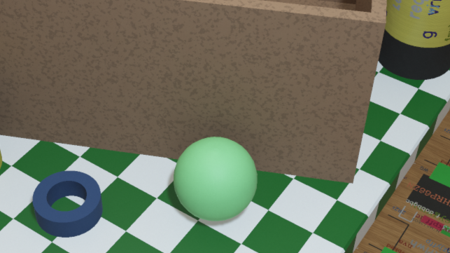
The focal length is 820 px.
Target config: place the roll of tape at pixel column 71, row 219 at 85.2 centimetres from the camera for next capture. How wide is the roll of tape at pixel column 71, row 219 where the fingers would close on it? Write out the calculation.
Distance from the camera ≈ 65.1 cm
Endpoints: (34, 211), (100, 196)
Size in the image = √((100 - 34)² + (211 - 196)²) = 68 px
Actual size = distance from the camera · size in the image / focal length = 65.1 · 68 / 820 = 5.4 cm
